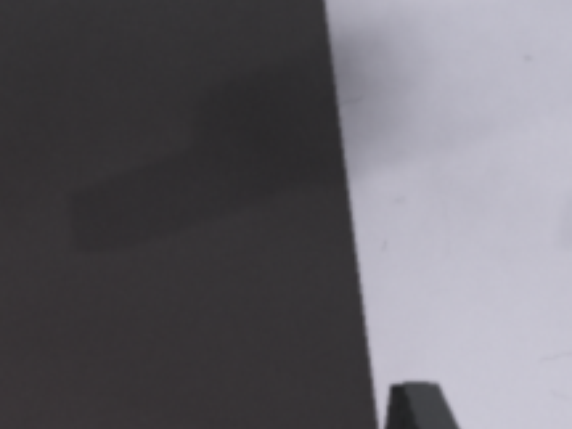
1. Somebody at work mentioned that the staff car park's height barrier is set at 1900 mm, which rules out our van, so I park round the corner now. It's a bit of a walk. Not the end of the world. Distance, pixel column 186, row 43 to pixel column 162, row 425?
85 mm
